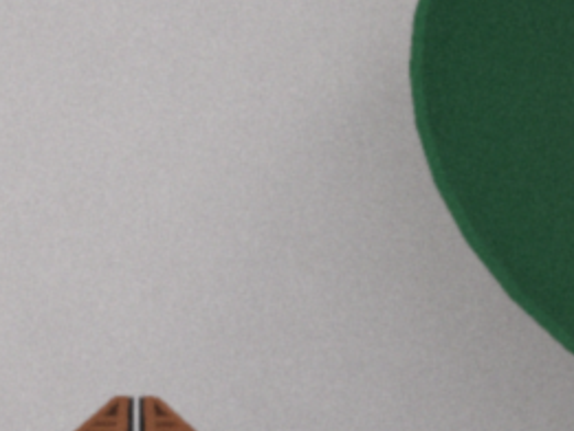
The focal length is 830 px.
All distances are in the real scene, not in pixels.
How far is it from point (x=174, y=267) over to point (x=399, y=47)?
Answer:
9.6 cm
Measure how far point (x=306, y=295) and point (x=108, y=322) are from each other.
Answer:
5.6 cm
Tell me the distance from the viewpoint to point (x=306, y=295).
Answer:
23.4 cm
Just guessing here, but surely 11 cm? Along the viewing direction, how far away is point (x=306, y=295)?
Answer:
23.4 cm
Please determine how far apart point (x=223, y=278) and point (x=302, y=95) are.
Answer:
6.1 cm
